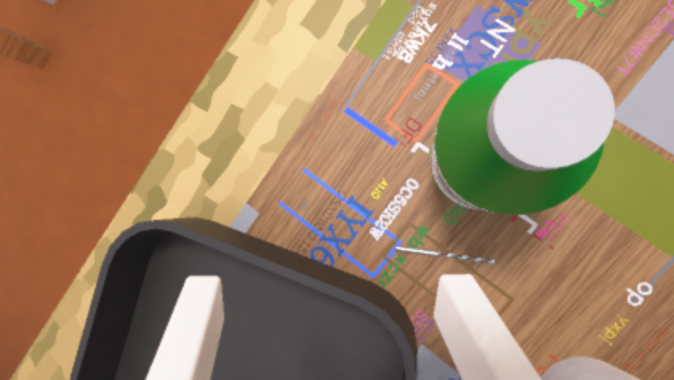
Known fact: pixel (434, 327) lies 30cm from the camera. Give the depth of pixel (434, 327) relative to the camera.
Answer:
30cm.
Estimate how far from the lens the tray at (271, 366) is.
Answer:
The camera is 31.9cm from the tray at (271, 366).
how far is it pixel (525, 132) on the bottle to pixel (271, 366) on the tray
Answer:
I get 26.3cm.
